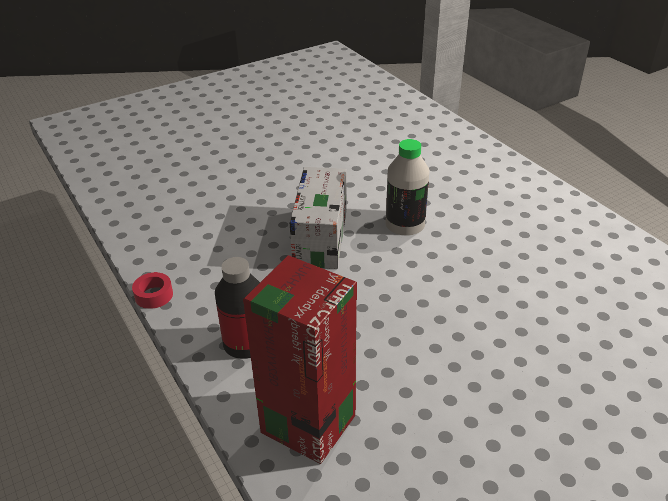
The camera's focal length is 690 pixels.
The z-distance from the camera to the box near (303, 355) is 611 millimeters.
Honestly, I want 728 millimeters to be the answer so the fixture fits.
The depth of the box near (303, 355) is 611 millimeters.
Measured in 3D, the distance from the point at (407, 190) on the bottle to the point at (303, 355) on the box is 400 millimeters.
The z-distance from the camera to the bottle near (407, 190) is 947 millimeters.
